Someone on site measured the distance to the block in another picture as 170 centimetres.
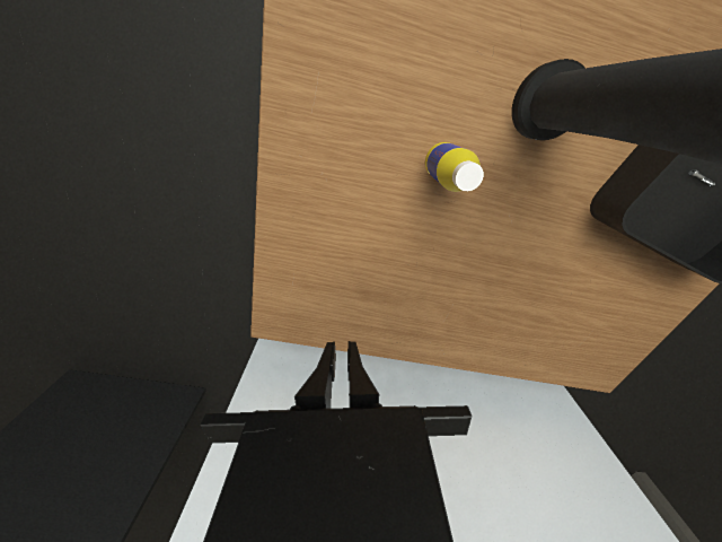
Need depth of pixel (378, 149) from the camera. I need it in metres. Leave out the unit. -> 0.405
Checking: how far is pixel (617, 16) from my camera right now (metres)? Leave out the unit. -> 0.335
